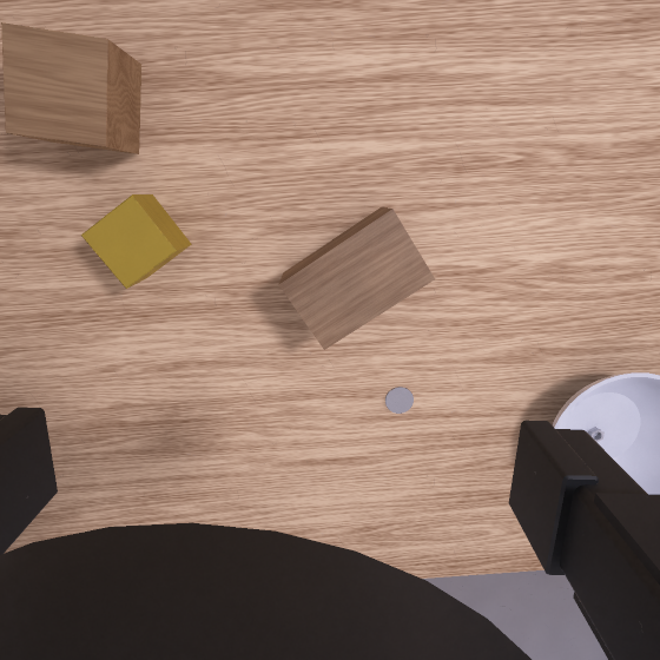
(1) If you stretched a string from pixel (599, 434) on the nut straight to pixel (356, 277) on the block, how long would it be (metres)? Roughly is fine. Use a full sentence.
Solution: In the real scene, pixel (599, 434) on the nut and pixel (356, 277) on the block are separated by 0.23 meters, point to point.
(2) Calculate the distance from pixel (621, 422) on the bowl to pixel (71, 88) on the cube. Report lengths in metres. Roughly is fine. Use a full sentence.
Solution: In the real scene, pixel (621, 422) on the bowl and pixel (71, 88) on the cube are separated by 0.43 meters, point to point.
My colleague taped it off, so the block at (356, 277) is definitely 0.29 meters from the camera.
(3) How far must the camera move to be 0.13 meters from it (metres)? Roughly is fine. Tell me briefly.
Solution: Going by the figure you gave, it's 0.16 meters.
